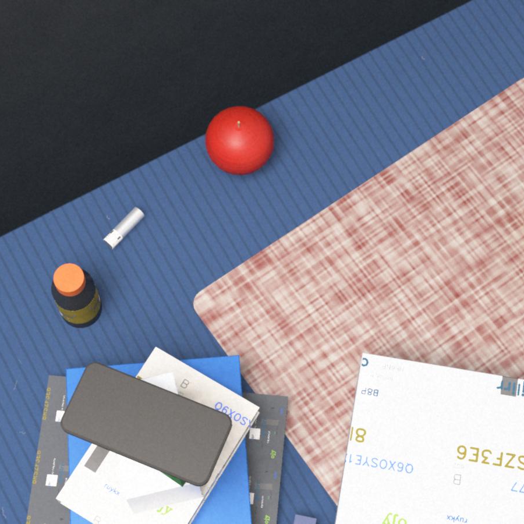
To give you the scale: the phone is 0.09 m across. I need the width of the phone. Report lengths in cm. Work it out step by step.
Actual size ≈ 9.0 cm (as stated)
So the width is 9.0 cm.
